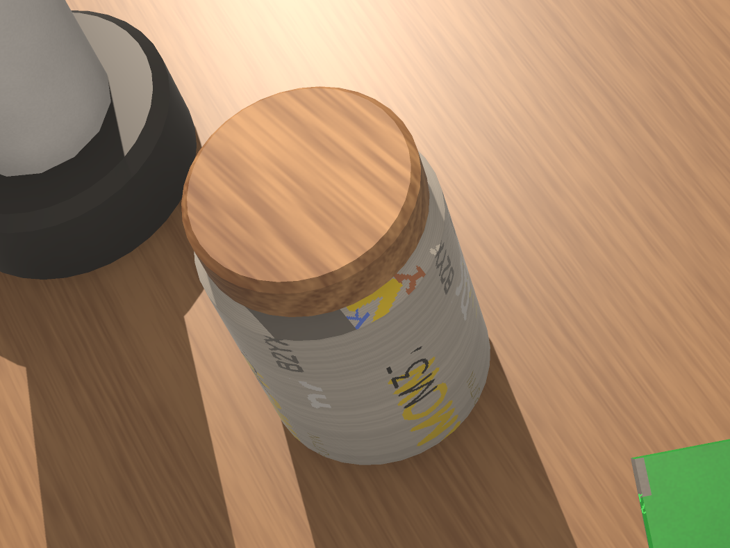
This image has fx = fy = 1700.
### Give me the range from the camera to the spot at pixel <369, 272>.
approximately 39 centimetres

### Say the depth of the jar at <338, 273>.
approximately 38.7 centimetres

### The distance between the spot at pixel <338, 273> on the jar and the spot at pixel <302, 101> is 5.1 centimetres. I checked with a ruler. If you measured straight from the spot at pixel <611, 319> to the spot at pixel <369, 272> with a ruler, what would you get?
approximately 11.1 centimetres

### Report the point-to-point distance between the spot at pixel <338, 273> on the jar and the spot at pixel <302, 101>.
5.1 centimetres

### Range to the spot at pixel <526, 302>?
approximately 48.8 centimetres

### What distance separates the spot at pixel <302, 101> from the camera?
approximately 41.7 centimetres

